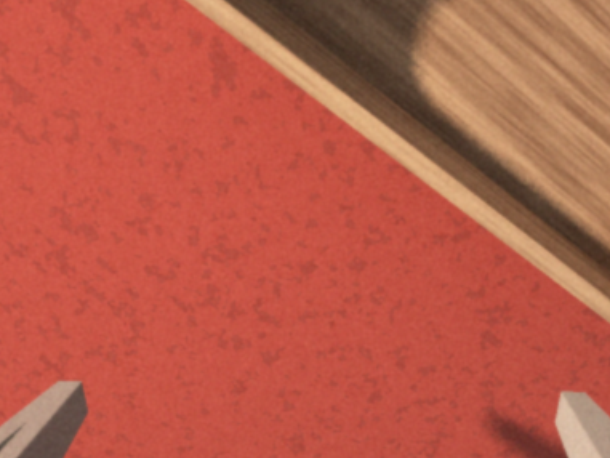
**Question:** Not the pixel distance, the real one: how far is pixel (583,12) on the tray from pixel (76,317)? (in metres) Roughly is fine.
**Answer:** 0.17 meters

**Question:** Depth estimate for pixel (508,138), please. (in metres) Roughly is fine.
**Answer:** 0.14 meters

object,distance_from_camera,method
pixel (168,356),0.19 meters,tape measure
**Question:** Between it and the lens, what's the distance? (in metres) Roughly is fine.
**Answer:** 0.19 meters

